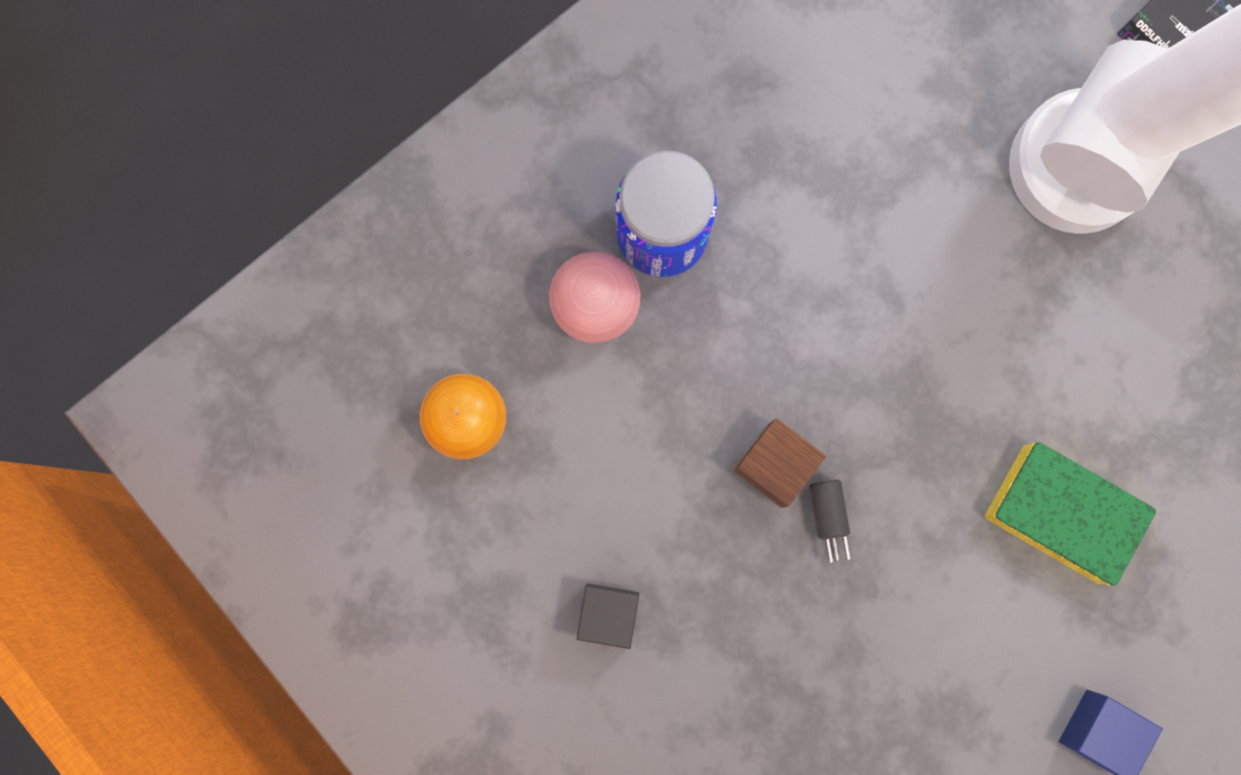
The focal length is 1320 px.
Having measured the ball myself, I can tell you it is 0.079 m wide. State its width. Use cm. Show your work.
Actual span ≈ 7.9 cm (from the question)
No estimate is needed, so the answer is 7.9 cm.
